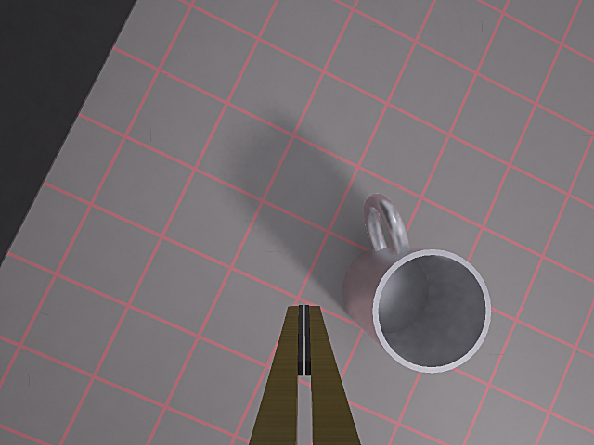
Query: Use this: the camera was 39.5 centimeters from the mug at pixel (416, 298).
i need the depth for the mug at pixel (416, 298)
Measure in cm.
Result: 39.5 centimeters
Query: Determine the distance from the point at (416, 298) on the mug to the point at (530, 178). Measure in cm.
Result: about 17.7 centimeters
